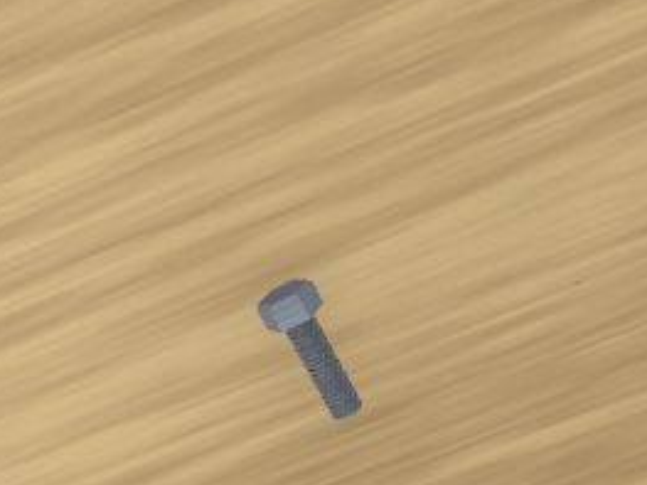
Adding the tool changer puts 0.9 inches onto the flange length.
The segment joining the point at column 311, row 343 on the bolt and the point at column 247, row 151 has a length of 1.1 inches.
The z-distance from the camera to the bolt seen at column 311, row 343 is 6.1 inches.
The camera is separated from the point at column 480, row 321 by 6.3 inches.
